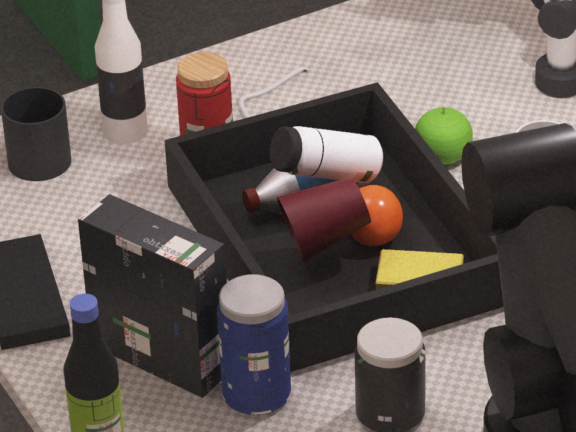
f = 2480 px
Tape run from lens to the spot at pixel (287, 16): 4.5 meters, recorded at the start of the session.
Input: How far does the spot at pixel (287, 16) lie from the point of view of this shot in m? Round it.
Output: 4.5
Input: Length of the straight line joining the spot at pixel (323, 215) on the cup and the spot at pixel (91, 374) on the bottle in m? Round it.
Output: 0.4
